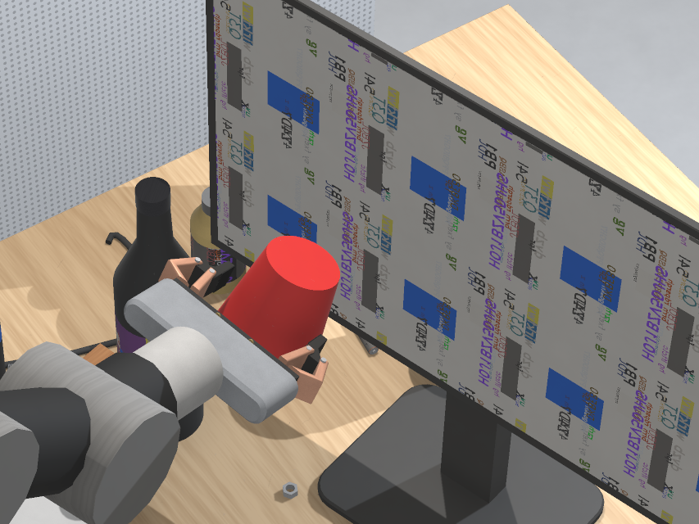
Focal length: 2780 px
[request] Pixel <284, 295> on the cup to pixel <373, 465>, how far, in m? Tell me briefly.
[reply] A string stretched from pixel <284, 295> on the cup to pixel <373, 465> would measure 0.38m.
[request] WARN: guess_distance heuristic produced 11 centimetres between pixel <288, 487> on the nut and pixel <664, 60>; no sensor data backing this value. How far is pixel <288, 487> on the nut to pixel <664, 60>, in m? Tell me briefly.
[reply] The direct distance between pixel <288, 487> on the nut and pixel <664, 60> works out to 1.46m.
